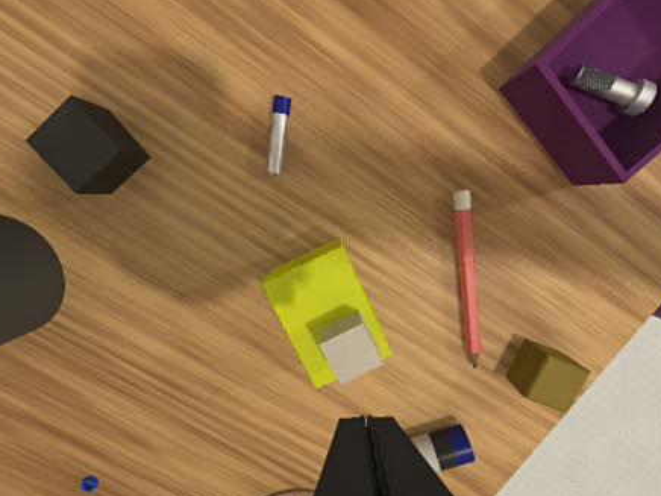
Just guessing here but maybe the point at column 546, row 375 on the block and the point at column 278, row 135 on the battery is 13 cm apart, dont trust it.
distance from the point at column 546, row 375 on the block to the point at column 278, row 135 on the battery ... 22 cm.
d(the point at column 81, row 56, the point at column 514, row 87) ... 25.2 cm.
